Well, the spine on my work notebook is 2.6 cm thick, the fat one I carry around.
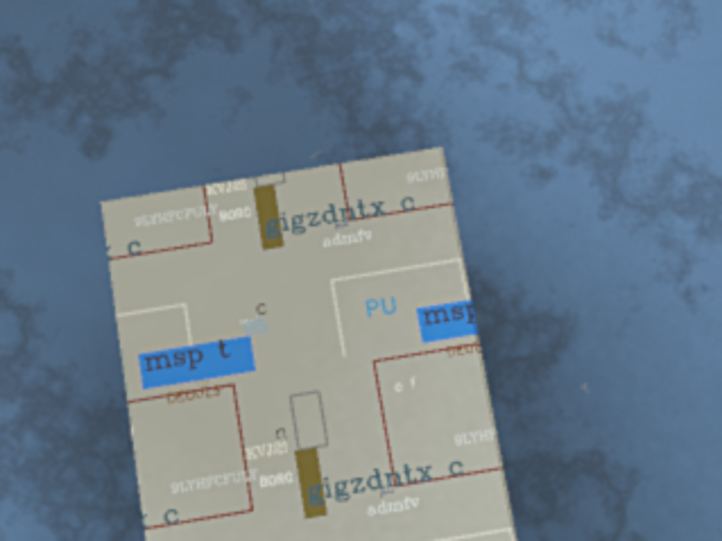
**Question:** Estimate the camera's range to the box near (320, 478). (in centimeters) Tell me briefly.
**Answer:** 44.3 cm or so.

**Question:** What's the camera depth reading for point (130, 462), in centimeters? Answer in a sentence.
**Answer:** It's roughly 51.2 cm from the lens.

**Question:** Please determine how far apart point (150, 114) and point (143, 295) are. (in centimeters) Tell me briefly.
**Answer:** Just about 9.5 cm.

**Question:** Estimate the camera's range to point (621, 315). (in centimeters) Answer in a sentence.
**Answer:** Its depth is about 52 cm.

